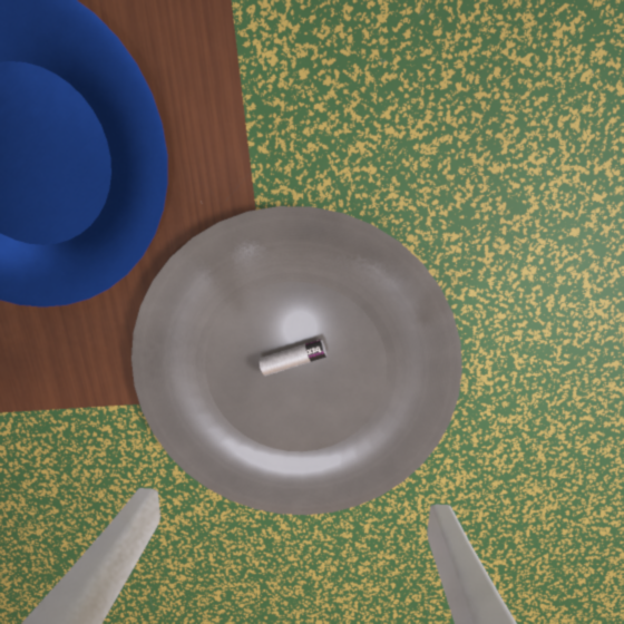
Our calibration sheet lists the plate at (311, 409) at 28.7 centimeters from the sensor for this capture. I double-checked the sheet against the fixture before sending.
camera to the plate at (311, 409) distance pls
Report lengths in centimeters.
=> 28.7 centimeters
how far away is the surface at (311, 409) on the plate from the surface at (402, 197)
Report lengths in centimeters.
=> 17.6 centimeters
